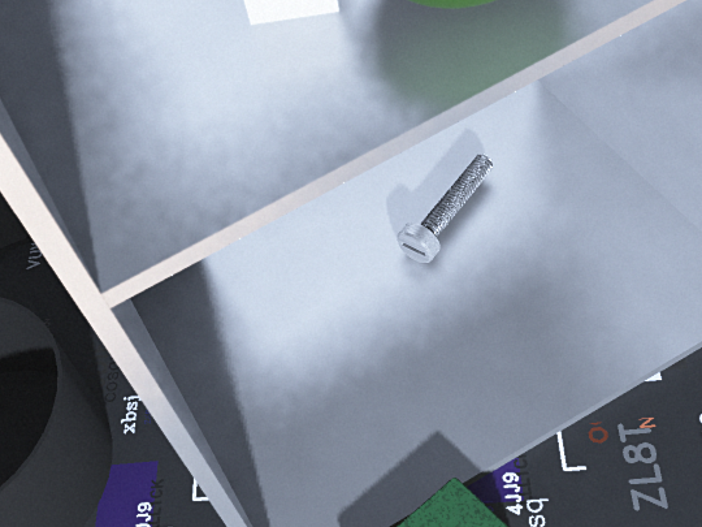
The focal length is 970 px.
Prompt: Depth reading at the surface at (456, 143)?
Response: Around 77.2 centimetres.

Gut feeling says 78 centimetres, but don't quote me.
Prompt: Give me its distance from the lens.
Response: Around 77.2 centimetres.

